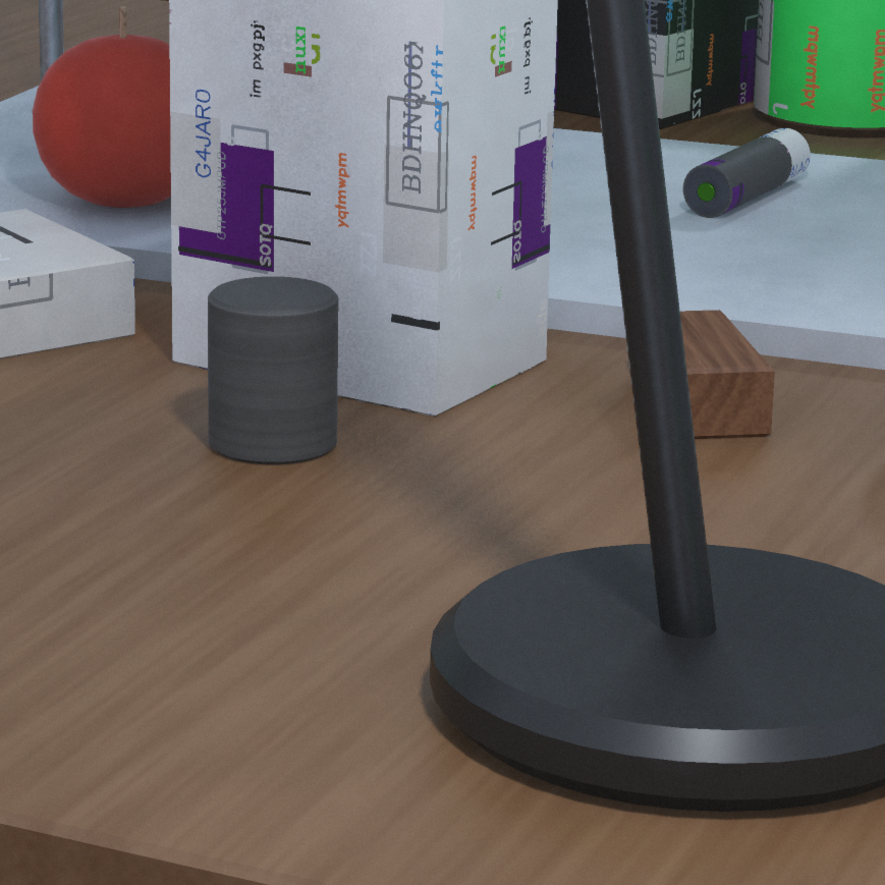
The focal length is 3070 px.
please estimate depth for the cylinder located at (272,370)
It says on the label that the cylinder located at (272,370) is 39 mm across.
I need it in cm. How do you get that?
True size: about 3.9 cm, as given
Opposite edges: (208, 370), (337, 370)
Size in pixels = 337 - 208 = 129 px
Depth = focal length * true size / size in pixels = 3070 * 3.9 / 129 = 92.8 cm
